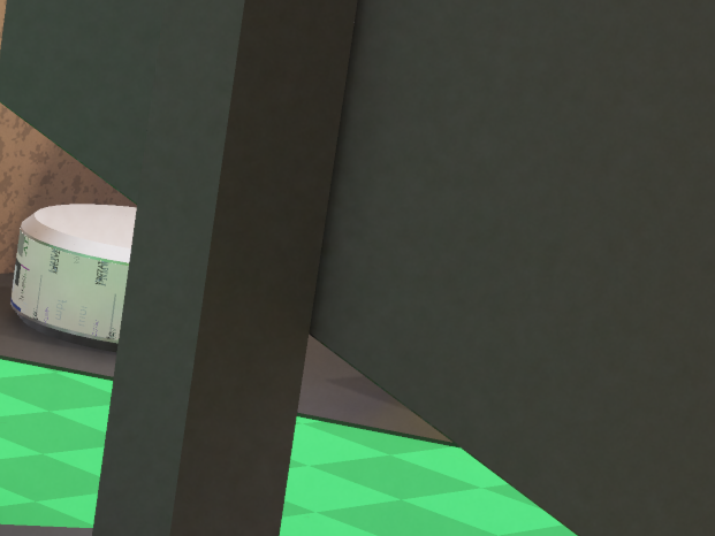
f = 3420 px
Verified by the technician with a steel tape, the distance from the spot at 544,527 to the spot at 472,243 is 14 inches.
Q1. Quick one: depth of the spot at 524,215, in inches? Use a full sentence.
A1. Relative to the camera, the spot at 524,215 sits at a depth of 26.7 inches.

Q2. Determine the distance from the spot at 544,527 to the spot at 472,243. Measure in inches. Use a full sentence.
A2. The spot at 544,527 and the spot at 472,243 are 14 inches apart.

